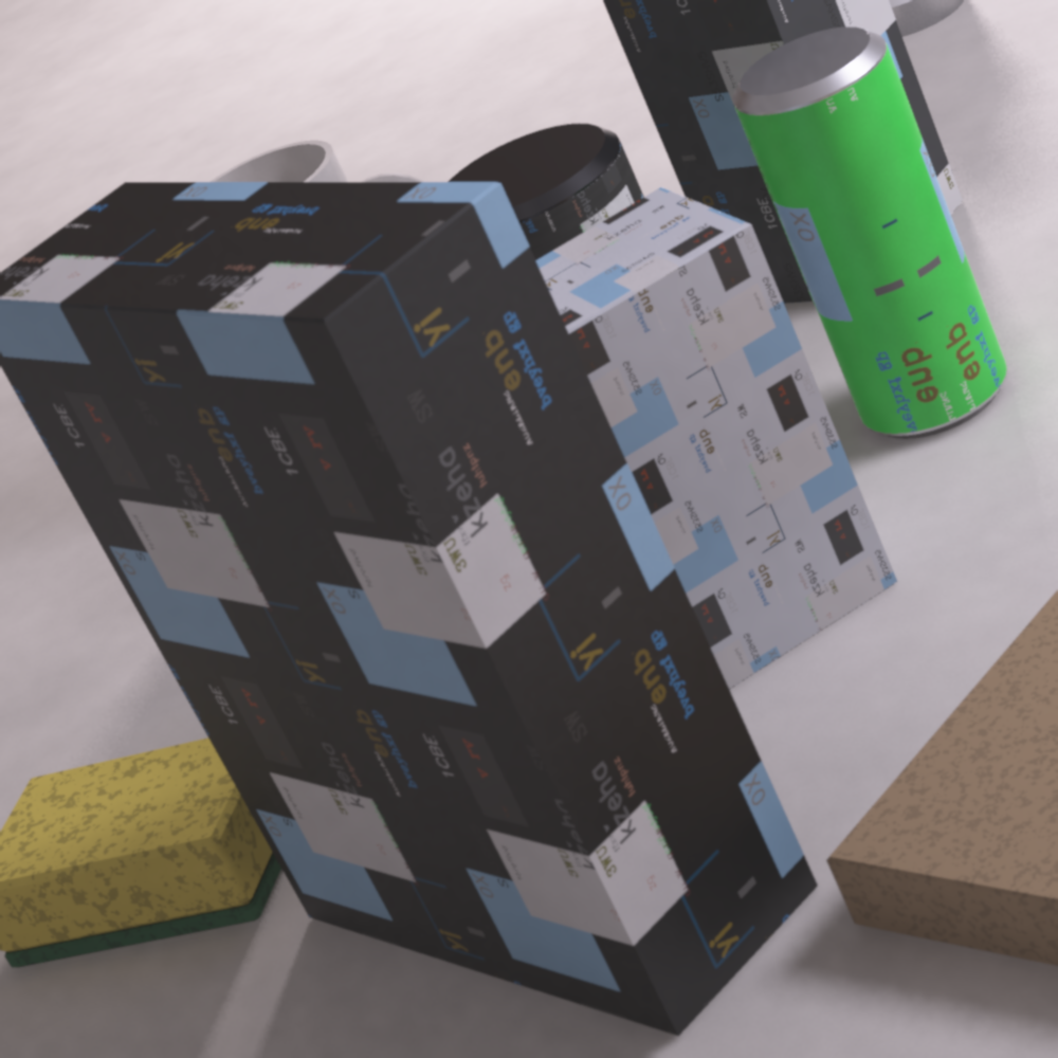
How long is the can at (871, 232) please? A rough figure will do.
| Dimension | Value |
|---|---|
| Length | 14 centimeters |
14 centimeters.

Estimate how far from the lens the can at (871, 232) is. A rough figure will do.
93 centimeters from the camera.

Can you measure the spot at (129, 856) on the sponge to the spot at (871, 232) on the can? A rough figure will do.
It comes to 31 centimeters.

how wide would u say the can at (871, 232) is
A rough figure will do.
5 centimeters

